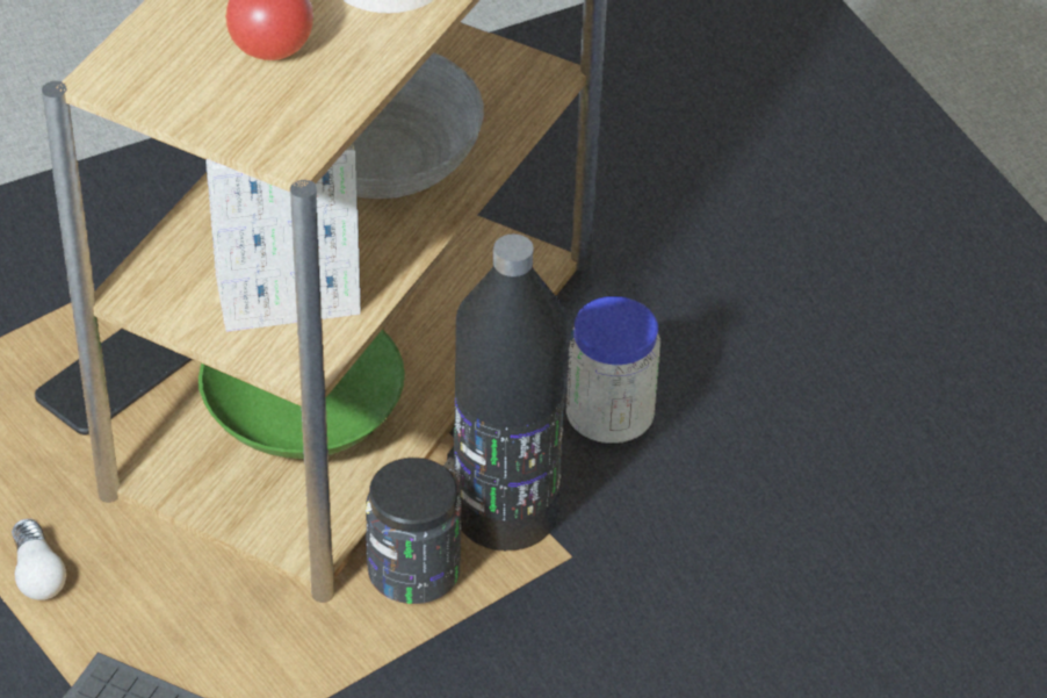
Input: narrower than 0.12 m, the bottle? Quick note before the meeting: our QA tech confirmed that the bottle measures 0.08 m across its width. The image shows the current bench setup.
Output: yes
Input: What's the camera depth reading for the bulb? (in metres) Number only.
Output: 2.09
